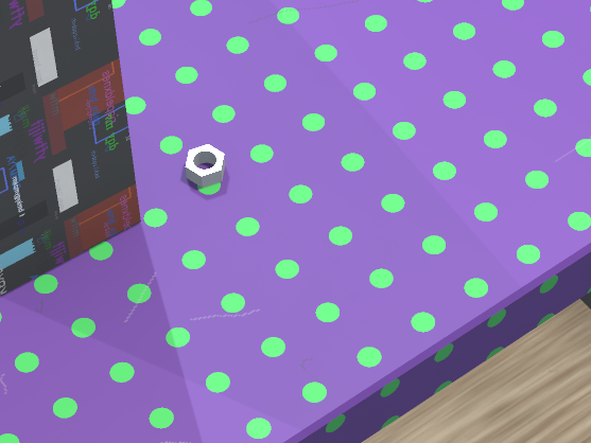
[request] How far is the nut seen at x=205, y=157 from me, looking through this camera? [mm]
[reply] Looks like 934 millimeters.
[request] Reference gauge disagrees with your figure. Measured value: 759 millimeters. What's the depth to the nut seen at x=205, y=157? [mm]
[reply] The camera is 759 millimeters from the nut seen at x=205, y=157.
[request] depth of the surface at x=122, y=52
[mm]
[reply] That's 787 millimeters.
